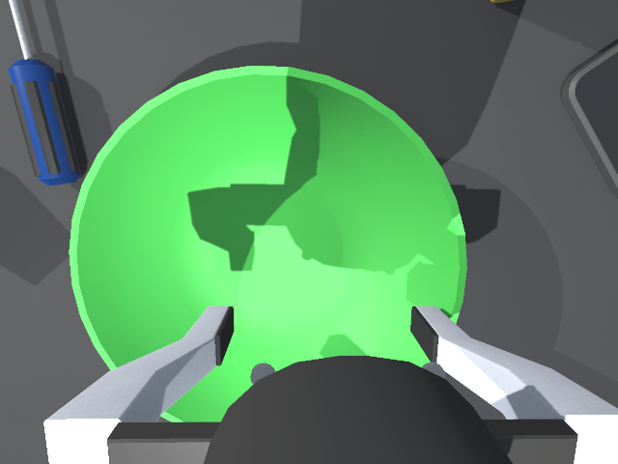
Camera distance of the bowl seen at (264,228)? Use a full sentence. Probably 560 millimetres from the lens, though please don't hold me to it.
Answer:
In camera coordinates, the bowl seen at (264,228) has a depth of 192 millimetres.
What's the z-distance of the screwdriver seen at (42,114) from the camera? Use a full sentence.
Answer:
The distance from the camera to the screwdriver seen at (42,114) is 169 millimetres.
